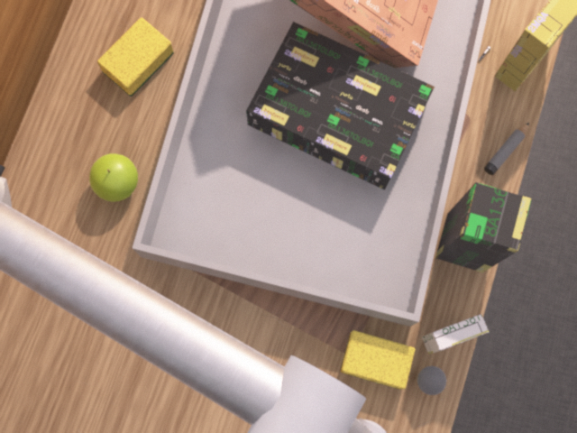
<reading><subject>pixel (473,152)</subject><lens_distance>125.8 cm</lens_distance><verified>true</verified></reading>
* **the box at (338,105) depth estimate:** 119.8 cm
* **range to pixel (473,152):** 125.8 cm
